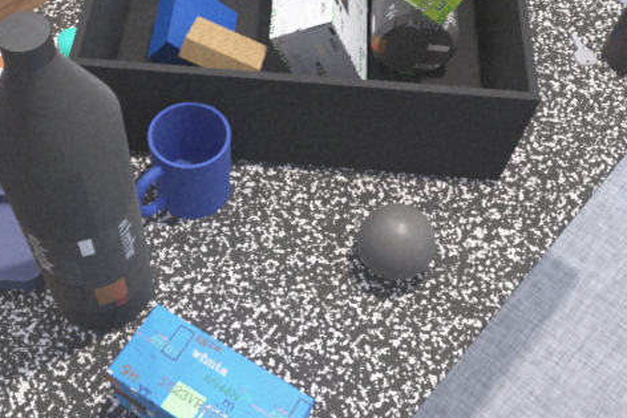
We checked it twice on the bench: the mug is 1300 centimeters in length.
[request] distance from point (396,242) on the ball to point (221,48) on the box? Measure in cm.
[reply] about 23.9 centimeters
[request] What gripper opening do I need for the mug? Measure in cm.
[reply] about 6.8 centimeters
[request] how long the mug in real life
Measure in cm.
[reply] I think there's been a mix-up: it looks like 10.3 centimeters, not 1300 centimeters.
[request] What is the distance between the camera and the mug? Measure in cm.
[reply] about 73.4 centimeters
